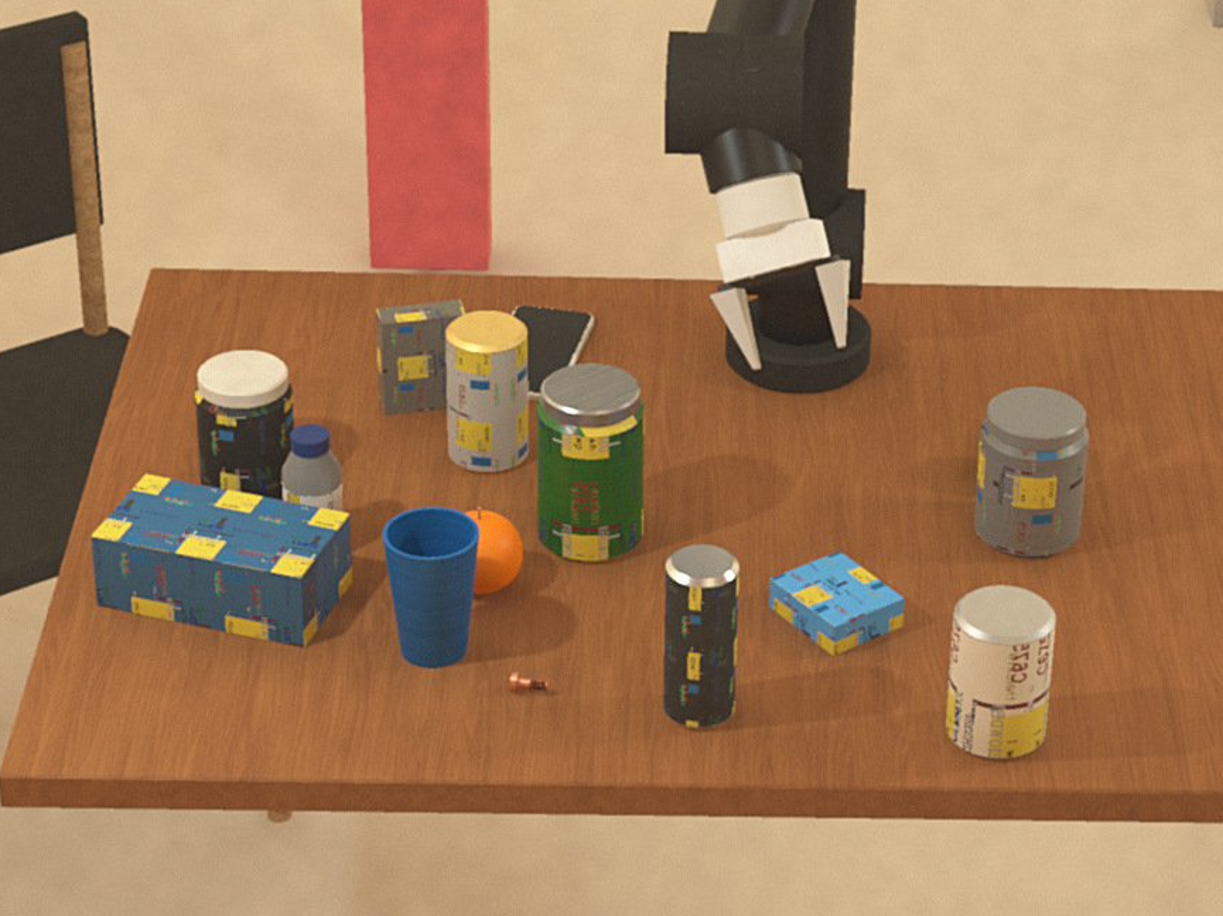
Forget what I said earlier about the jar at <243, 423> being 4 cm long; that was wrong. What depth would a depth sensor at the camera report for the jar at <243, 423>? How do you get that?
Actual span ≈ 11.3 cm
Opposite edges: (244, 351), (244, 492)
Span in pixels = 492 − 351 = 141 px
Focal length ≈ 3360 px
Distance = focal length × actual span ÷ span in pixels = 3360 × 11.3 ÷ 141 = 269.3 cm
